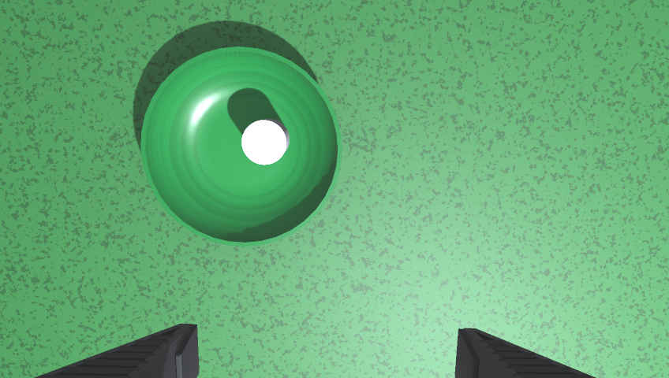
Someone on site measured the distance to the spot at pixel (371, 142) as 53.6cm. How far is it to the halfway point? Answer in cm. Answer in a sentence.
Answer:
That would be 26.8 cm.
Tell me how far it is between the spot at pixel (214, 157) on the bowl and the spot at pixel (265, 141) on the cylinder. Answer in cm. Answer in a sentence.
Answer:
It comes to 8 cm.
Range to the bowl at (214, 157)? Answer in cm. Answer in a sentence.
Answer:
That's 52.8 cm.
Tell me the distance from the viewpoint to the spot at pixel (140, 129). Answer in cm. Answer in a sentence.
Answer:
The depth is 52.6 cm.
